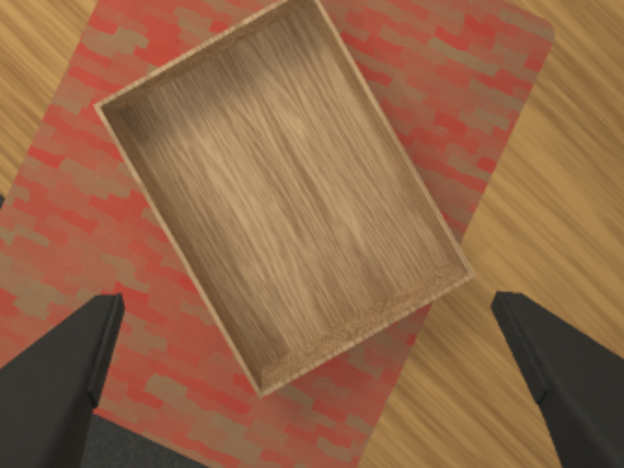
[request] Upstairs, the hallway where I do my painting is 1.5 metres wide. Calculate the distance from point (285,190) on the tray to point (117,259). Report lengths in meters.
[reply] 0.137 meters.
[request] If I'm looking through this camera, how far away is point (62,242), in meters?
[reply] 0.362 meters.
